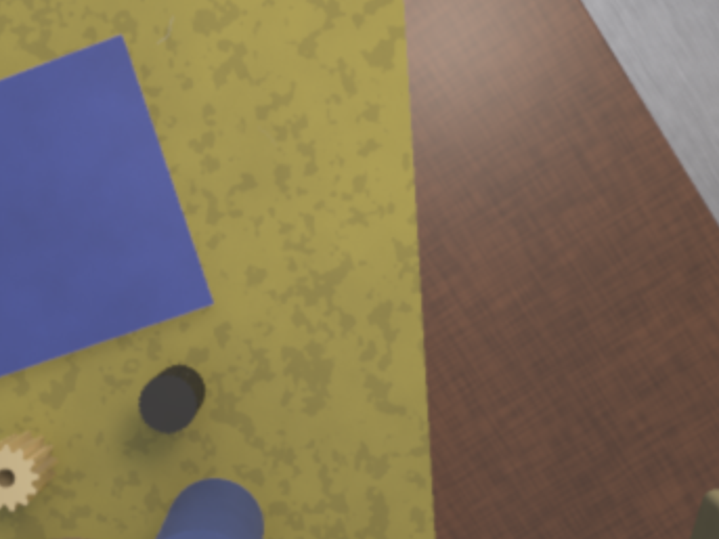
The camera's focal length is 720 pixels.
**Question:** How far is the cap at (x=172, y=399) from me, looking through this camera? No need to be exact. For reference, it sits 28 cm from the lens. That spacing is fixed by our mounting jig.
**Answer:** 28 cm

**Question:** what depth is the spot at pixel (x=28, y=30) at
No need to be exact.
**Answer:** Approximately 31 cm

